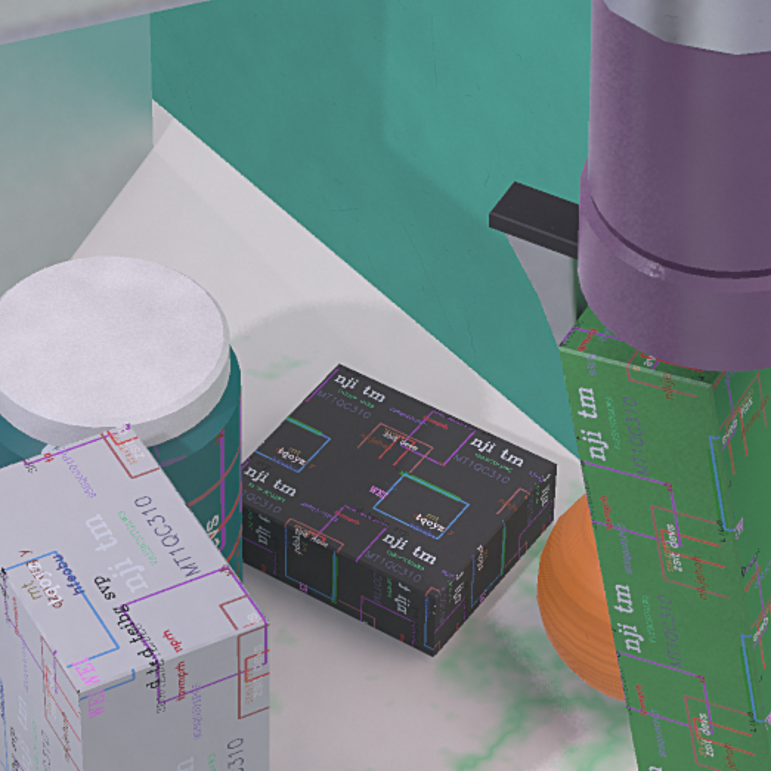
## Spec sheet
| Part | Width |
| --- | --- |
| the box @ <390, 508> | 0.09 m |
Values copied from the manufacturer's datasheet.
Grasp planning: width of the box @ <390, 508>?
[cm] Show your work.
Actual size = 9.0 cm, as given
No estimate is needed, so the answer is 9.0 cm.
